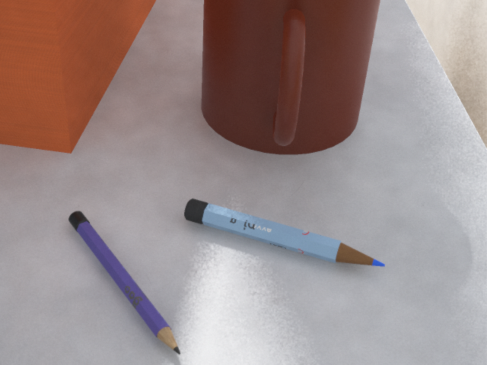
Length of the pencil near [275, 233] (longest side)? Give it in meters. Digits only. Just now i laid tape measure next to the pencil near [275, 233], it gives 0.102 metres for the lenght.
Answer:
0.102
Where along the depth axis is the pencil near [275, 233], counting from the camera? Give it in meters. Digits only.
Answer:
0.359
